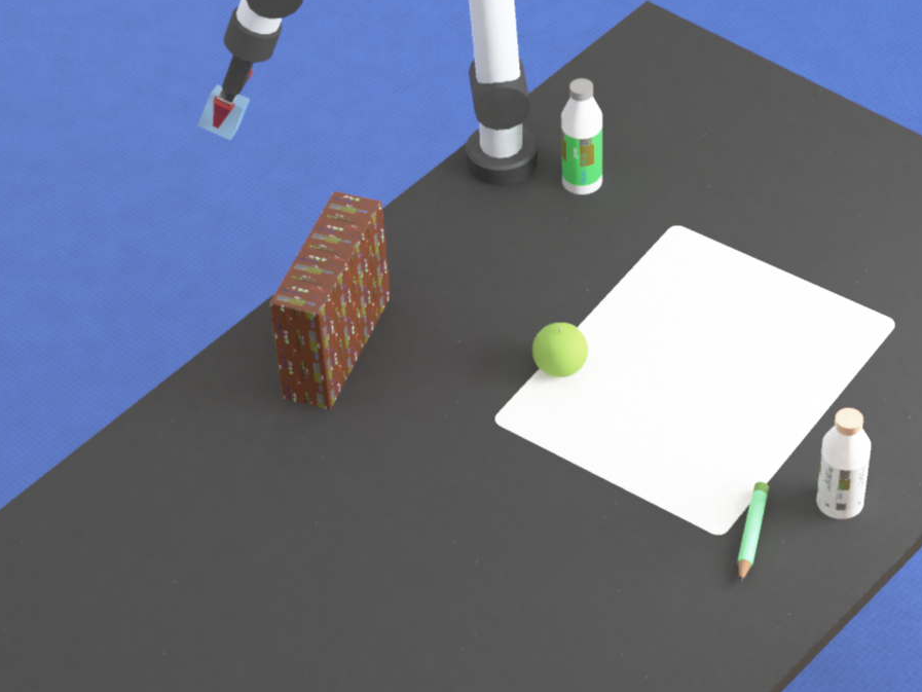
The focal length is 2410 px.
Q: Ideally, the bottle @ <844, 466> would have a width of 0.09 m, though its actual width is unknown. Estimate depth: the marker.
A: 2.76 m
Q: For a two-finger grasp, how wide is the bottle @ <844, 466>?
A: 0.05 m
